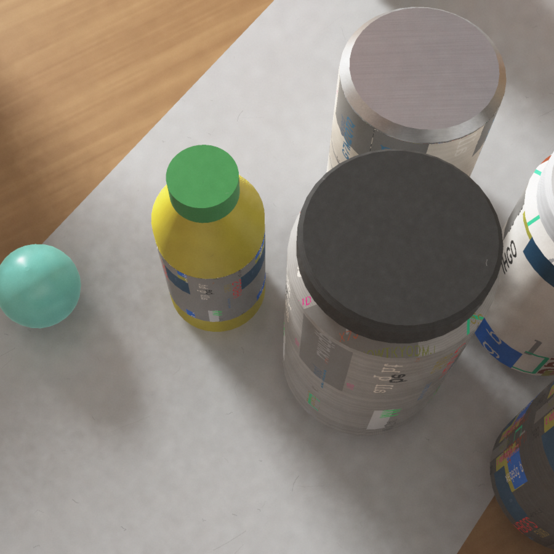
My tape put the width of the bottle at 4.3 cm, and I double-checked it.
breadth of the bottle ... 4.3 cm
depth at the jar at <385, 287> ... 26.2 cm
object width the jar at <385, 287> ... 6.6 cm
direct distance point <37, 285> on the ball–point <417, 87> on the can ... 17.7 cm
